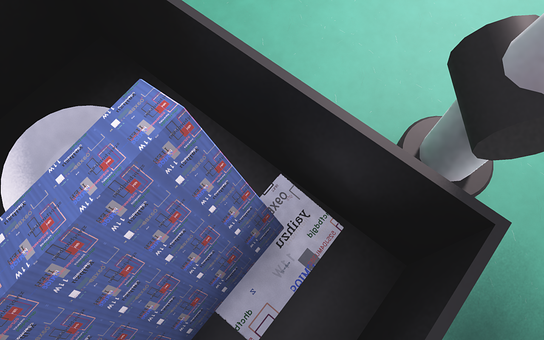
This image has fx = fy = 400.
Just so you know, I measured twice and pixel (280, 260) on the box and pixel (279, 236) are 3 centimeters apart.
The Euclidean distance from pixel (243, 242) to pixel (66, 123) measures 31 centimeters.
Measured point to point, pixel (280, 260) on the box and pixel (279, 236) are 3 centimeters apart.
